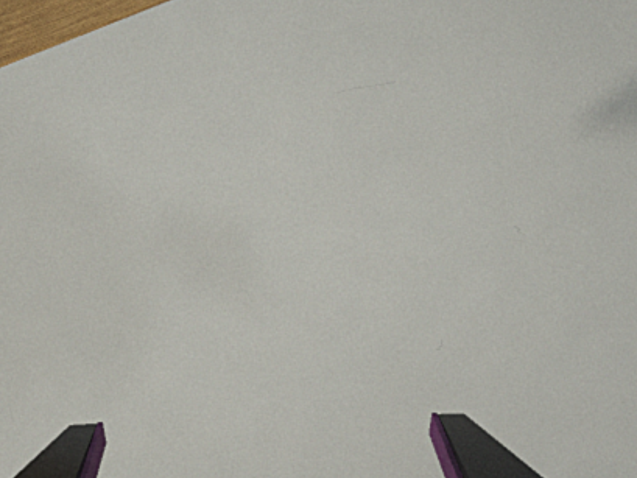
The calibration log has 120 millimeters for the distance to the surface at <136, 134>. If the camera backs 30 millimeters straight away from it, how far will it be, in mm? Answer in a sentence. It works out to 150 millimeters.
